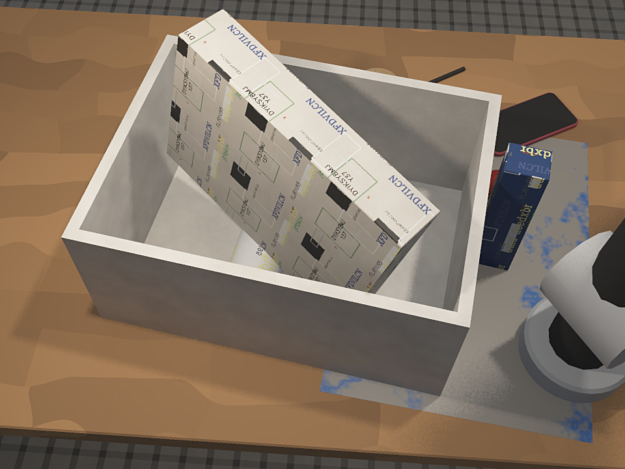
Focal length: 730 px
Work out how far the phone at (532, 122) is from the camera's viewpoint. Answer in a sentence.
Along the camera's viewing axis, the phone at (532, 122) is 1021 mm out.
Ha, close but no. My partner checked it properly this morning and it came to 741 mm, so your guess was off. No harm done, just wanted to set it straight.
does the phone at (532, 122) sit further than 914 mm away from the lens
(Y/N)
N
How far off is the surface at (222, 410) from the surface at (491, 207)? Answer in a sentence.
The distance from the surface at (491, 207) to the surface at (222, 410) is 268 mm.
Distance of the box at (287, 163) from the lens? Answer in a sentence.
The z-distance from the camera to the box at (287, 163) is 496 mm.
